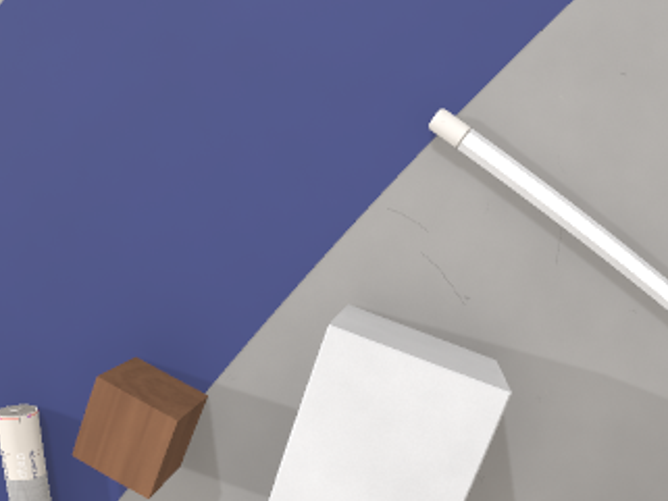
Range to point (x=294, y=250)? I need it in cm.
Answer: Around 26.9 cm.
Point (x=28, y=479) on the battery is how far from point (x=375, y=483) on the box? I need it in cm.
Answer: Around 17 cm.
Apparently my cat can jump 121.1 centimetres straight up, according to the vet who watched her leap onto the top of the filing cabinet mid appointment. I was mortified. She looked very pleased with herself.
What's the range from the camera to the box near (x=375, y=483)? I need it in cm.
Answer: Around 21.4 cm.
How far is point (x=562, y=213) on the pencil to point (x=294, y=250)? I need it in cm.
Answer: Around 10.7 cm.
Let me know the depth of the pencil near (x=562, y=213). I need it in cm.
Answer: Around 24.4 cm.
